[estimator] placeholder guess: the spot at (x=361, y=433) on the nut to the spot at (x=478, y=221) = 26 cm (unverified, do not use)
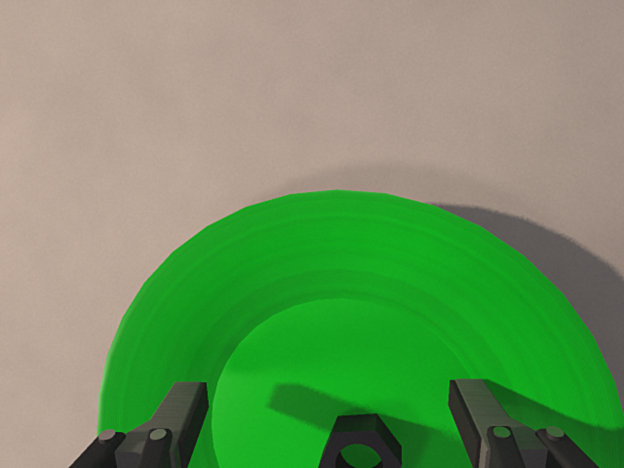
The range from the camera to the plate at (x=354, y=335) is 18 cm.
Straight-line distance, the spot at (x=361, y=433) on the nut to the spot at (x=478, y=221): 8 cm.
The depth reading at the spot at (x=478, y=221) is 17 cm.
